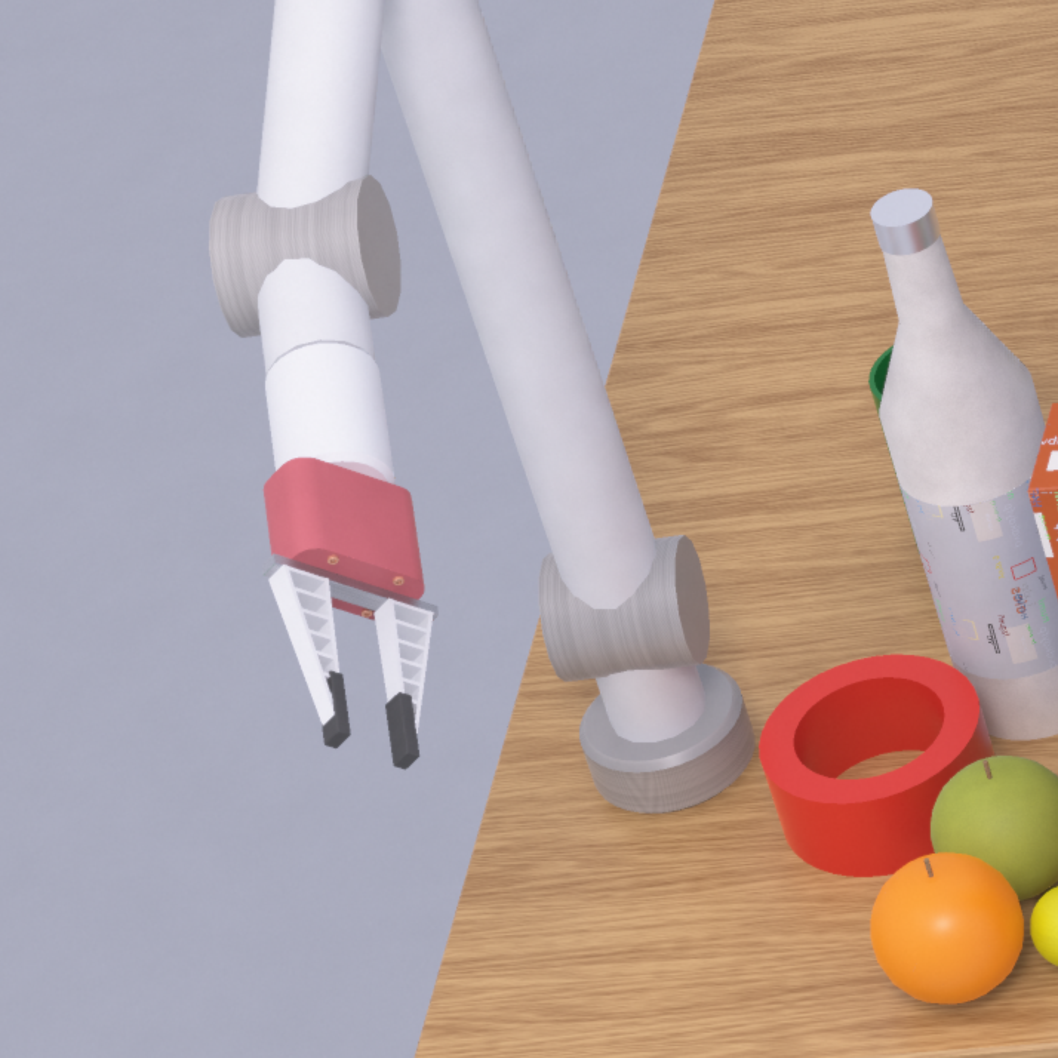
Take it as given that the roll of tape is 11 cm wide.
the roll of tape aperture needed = 11 cm
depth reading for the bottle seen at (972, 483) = 306 cm
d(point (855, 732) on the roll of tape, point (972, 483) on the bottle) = 17 cm
